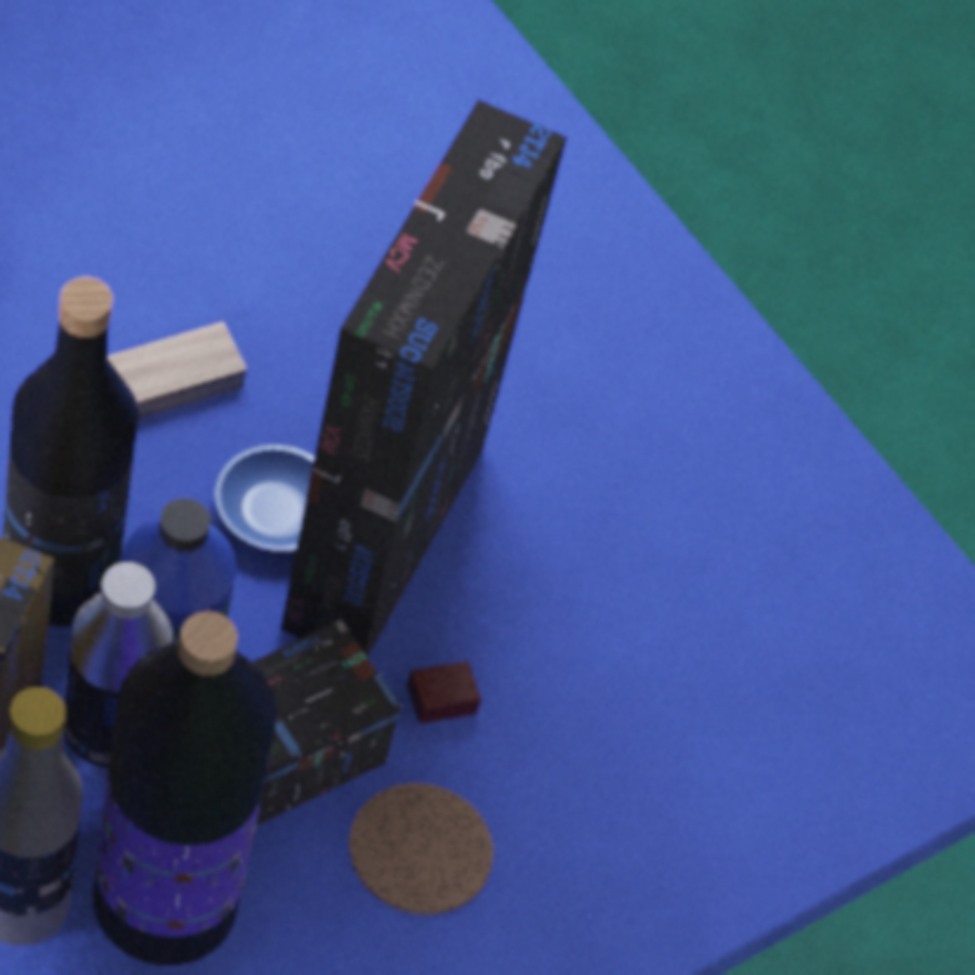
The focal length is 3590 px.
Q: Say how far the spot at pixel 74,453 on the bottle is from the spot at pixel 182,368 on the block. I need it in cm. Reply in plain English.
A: Approximately 27 cm.
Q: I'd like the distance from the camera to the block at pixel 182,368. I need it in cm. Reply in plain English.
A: I'd estimate 236 cm.
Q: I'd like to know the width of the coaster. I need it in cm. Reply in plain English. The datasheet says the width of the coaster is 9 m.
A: Roughly 9 cm. The 9 m figure must have the wrong number or unit.
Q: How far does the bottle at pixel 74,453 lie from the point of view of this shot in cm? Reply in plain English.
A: 211 cm from the camera.
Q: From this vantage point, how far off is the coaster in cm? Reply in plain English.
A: It's roughly 219 cm from the lens.
